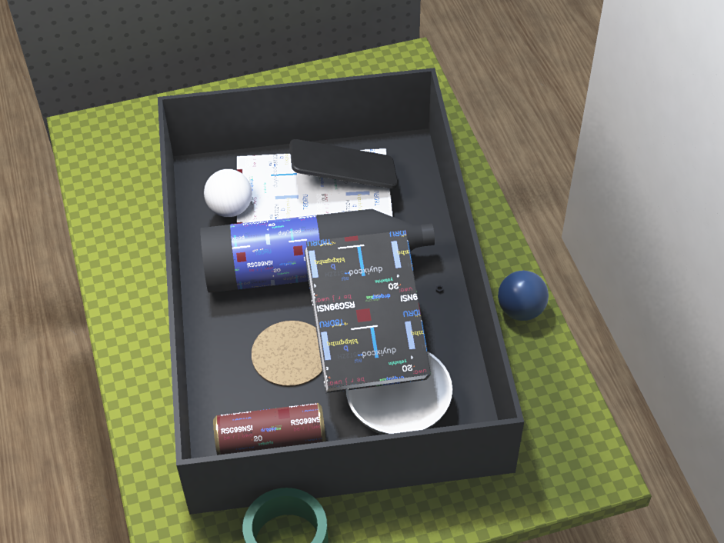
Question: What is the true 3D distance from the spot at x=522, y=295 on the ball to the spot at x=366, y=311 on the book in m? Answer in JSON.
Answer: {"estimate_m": 0.22}

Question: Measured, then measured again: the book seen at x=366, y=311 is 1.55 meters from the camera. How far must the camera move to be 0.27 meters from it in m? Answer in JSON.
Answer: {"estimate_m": 1.28}

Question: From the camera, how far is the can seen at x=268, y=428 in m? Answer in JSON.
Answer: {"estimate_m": 1.51}

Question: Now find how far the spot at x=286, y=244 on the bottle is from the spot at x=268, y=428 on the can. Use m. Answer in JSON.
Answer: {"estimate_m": 0.26}

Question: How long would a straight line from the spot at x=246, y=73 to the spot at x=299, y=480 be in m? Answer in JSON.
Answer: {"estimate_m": 0.83}

